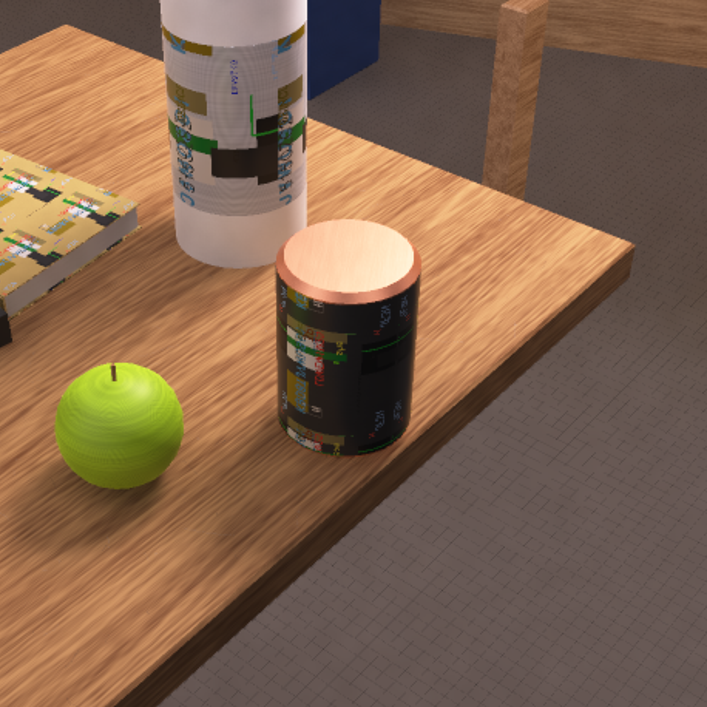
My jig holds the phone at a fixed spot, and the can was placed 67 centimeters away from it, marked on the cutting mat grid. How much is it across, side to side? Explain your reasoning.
Distance from the camera ≈ 67.0 cm (from the question)
Opposite edges: (277, 338), (416, 338)
Size in pixels = 416 - 277 = 139 px
Focal length ≈ 1300 px
True size = distance from the camera * size in pixels / focal length = 67.0 * 139 / 1300 = 7.2 cm
